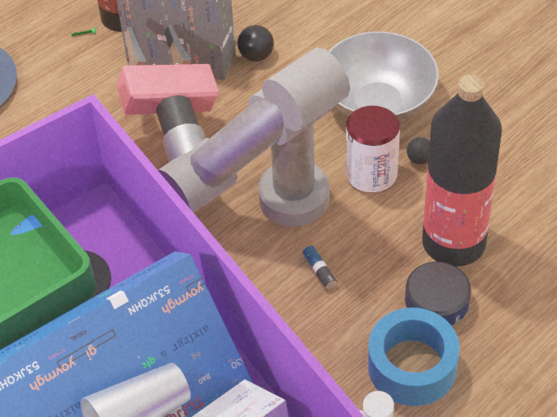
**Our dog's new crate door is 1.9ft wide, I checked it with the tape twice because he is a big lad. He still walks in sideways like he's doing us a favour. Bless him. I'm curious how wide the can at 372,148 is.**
0.2ft

